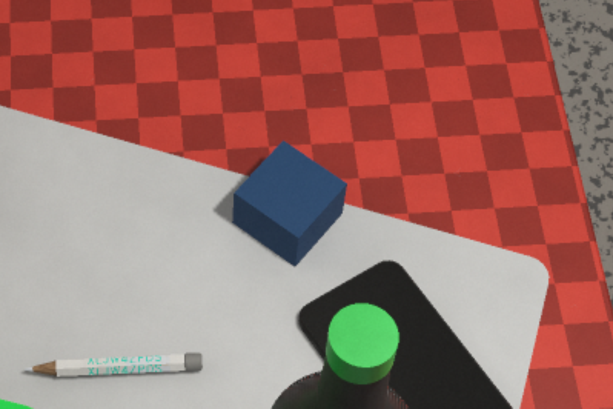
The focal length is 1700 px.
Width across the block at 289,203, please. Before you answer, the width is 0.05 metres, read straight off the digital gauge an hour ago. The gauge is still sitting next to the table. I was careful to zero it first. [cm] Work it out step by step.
True span ≈ 5.0 cm (your figure)
No estimate is needed, so the answer is 5.0 cm.
